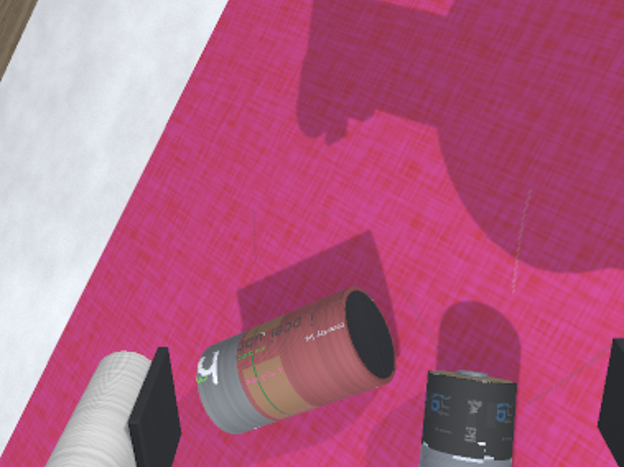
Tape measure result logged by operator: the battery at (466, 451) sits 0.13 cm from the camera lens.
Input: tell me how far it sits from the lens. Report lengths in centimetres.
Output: Roughly 17.8 cm. The 0.13 cm figure must have the wrong number or unit.
